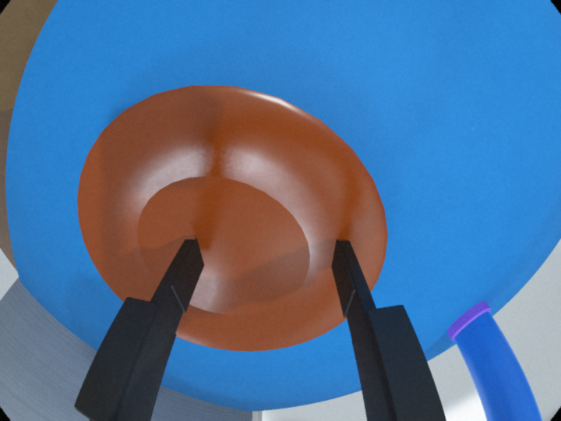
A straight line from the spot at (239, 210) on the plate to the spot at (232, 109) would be 2.2 inches long.
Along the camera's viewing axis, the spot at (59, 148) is 3.7 inches out.
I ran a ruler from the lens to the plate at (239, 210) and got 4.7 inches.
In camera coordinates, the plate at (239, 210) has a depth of 4.7 inches.
